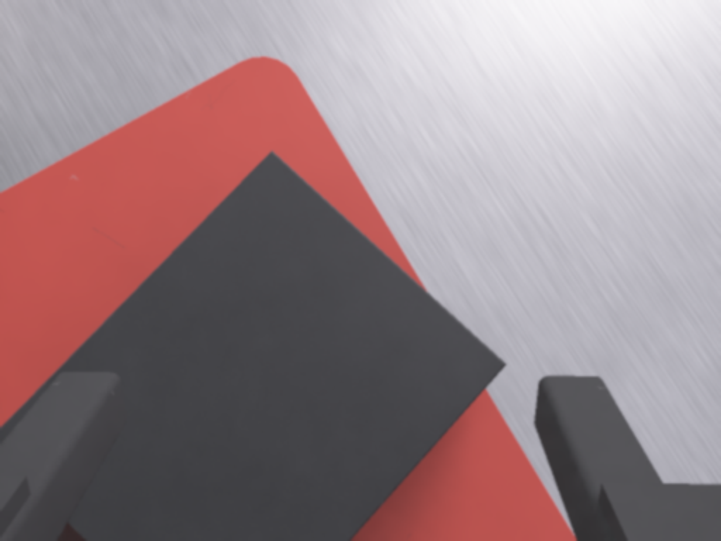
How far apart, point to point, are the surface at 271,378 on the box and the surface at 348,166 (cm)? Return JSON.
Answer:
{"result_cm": 9.8}
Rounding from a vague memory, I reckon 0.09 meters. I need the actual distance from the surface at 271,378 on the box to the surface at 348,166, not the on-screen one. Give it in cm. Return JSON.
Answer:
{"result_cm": 9.8}
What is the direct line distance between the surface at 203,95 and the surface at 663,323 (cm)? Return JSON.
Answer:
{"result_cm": 20.7}
